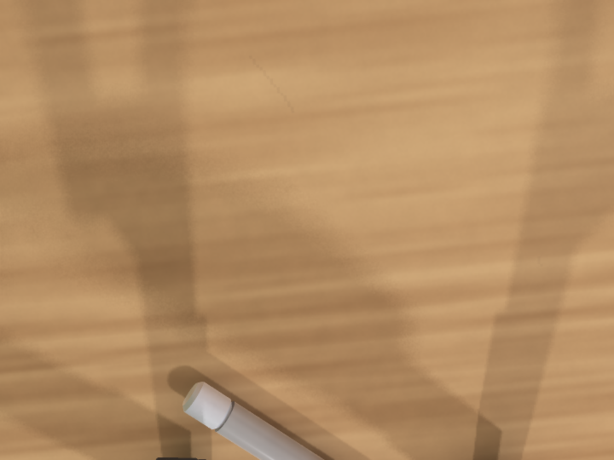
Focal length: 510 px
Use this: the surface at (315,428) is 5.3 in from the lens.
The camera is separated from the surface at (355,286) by 4.9 in.
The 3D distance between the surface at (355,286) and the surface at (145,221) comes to 2.1 in.
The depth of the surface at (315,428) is 5.3 in.
